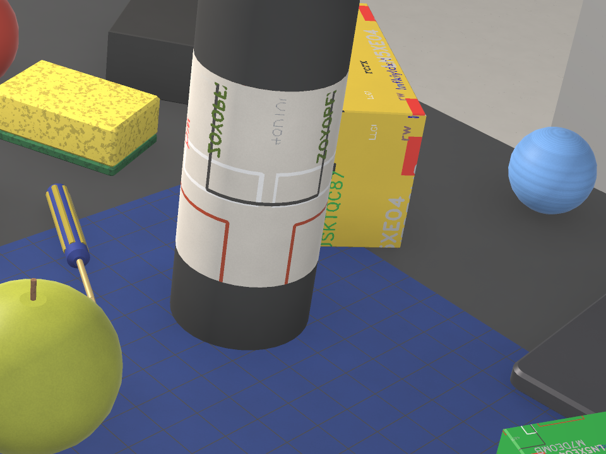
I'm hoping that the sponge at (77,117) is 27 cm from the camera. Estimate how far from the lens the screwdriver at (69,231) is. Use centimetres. Its depth is about 72.7 centimetres.
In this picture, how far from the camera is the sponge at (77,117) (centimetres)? Approximately 80.5 centimetres.
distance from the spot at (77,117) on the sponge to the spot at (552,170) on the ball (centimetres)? About 29.8 centimetres, straight-line.
